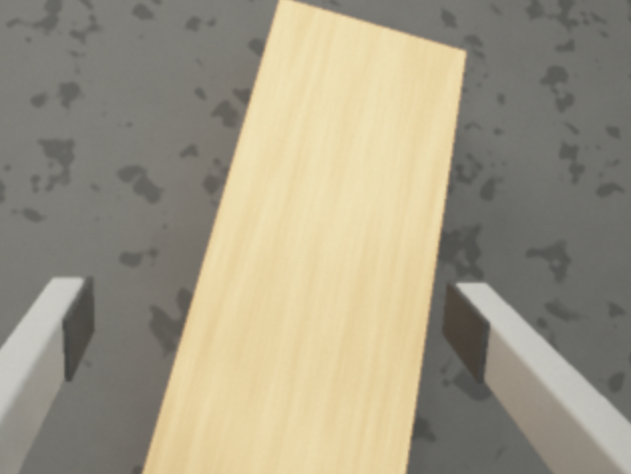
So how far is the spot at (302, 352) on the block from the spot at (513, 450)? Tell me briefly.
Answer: Roughly 71mm in a straight line.
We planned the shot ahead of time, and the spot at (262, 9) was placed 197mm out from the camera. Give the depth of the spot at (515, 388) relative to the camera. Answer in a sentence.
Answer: It's 116mm away.
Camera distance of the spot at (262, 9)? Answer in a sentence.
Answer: The depth is 197mm.
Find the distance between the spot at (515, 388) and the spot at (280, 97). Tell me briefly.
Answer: 84mm
